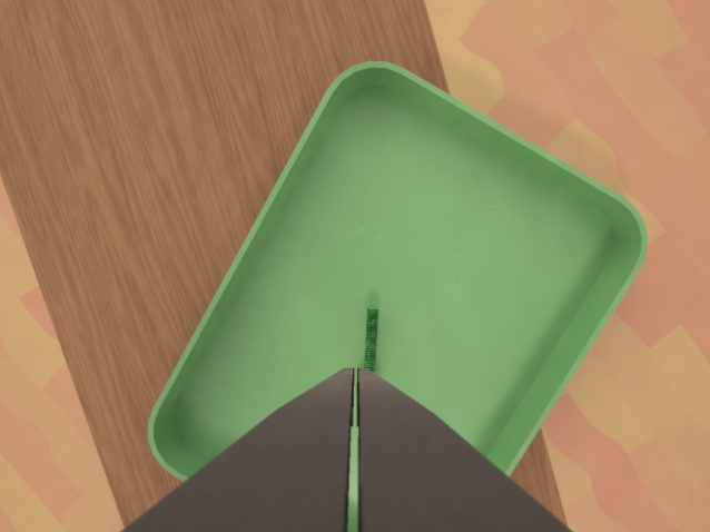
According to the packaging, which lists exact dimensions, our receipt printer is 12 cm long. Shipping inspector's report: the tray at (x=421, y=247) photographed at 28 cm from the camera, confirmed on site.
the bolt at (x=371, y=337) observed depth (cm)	28
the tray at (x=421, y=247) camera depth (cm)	28
